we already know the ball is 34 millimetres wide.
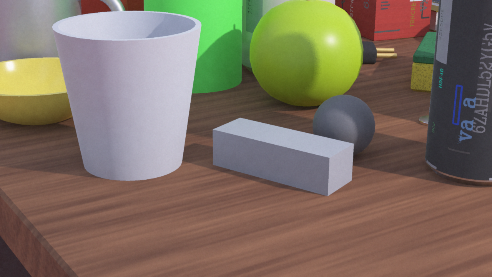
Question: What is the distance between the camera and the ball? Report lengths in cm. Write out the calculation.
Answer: True span ≈ 3.4 cm (as stated)
Edge pixels: (318, 107), (373, 136)
Span in pixels = √((373 - 318)² + (136 - 107)²) = 62 px
Focal length ≈ 800 px
Depth = focal length × true span / span in pixels = 800 × 3.4 / 62 = 43.9 cm
